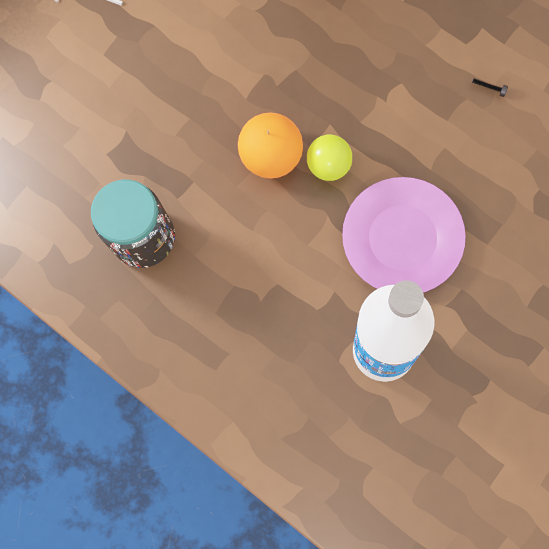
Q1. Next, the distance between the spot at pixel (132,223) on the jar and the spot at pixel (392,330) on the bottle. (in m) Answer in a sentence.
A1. Measured in 3D, the distance from the spot at pixel (132,223) on the jar to the spot at pixel (392,330) on the bottle is 0.335 m.

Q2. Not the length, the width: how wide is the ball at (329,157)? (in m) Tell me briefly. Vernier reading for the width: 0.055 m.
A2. Width-wise, the ball at (329,157) comes in at 0.055 m.

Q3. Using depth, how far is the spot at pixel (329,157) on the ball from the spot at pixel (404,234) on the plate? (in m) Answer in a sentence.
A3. The spot at pixel (329,157) on the ball and the spot at pixel (404,234) on the plate are 0.134 m apart.

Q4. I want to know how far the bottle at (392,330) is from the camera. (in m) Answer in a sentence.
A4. Along the camera's viewing axis, the bottle at (392,330) is 0.823 m out.

